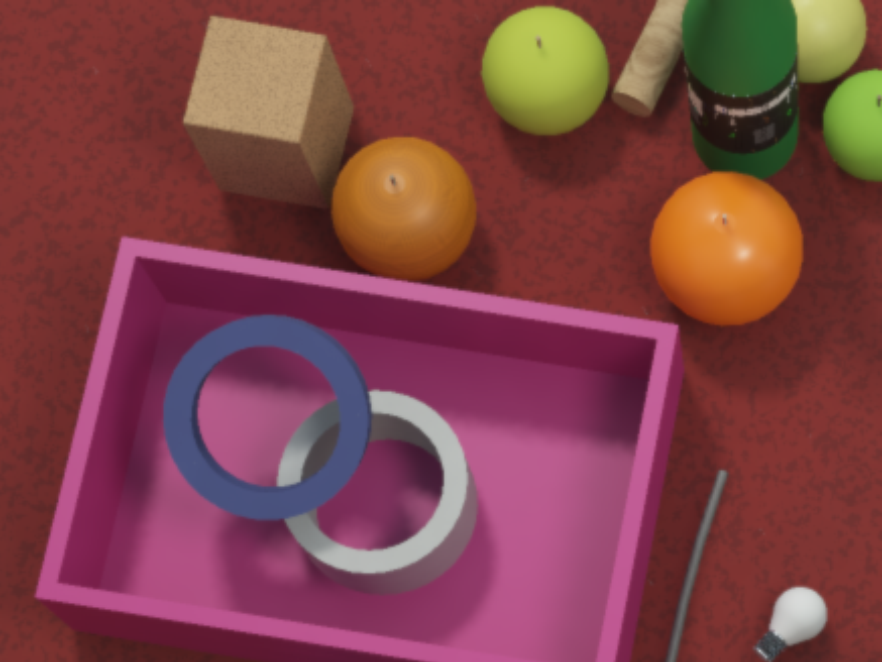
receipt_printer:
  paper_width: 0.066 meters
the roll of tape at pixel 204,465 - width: 0.1 meters
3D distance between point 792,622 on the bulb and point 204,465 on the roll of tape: 0.32 meters
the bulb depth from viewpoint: 1.43 meters
